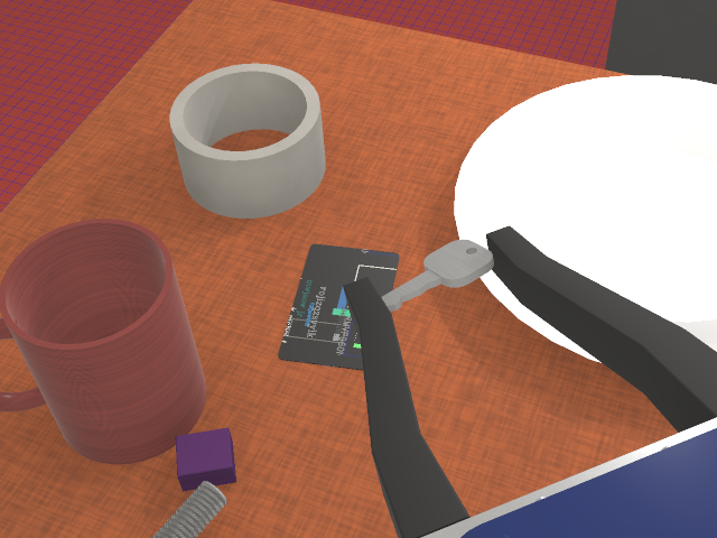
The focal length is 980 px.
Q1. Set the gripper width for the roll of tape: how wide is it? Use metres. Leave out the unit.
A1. 0.088

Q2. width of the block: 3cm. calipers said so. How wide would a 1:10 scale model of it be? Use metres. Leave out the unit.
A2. 0.003

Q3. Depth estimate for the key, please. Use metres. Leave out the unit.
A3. 0.37

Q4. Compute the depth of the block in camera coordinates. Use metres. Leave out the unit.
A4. 0.522

